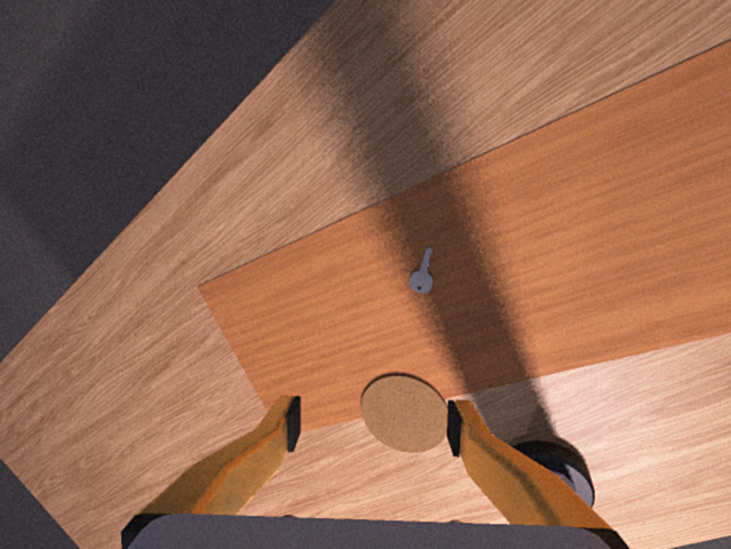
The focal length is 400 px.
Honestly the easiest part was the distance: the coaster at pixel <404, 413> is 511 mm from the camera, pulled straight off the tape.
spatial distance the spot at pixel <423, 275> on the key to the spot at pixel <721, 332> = 286 mm
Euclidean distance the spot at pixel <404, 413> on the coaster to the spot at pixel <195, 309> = 317 mm
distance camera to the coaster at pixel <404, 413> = 511 mm
